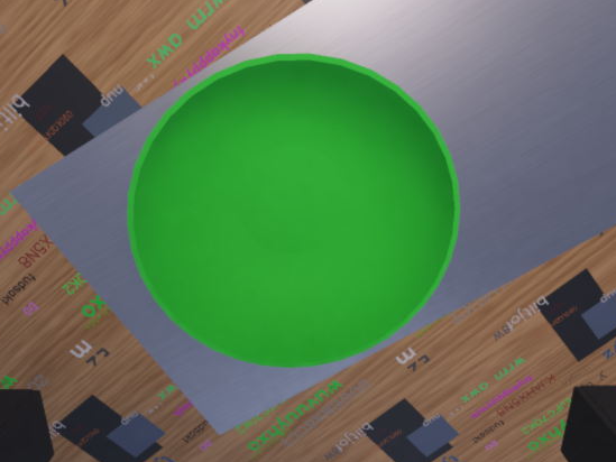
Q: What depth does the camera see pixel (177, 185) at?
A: It's about 264mm away.
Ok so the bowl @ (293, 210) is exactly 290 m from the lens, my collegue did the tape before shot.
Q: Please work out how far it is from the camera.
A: About 294mm, going by the photo. Is 290 m a typo?
